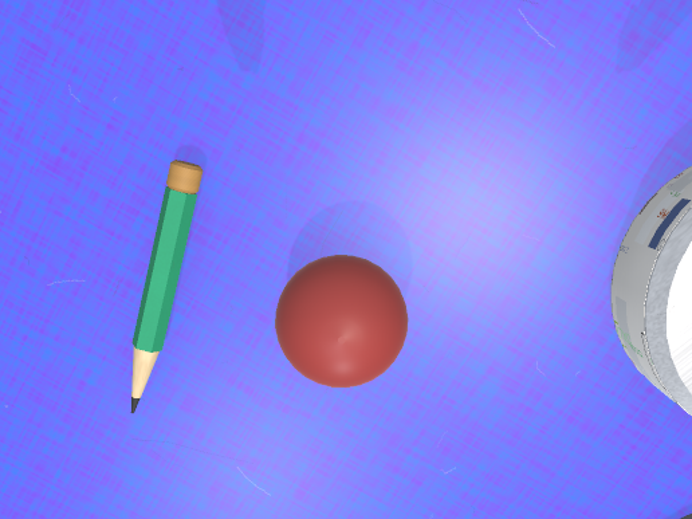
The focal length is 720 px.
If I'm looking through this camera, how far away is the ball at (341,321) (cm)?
19.5 cm
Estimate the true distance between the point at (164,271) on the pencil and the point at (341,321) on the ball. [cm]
6.3 cm
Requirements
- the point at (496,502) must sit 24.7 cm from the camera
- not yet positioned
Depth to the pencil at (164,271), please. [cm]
22.3 cm
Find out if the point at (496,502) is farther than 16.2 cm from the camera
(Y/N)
Y
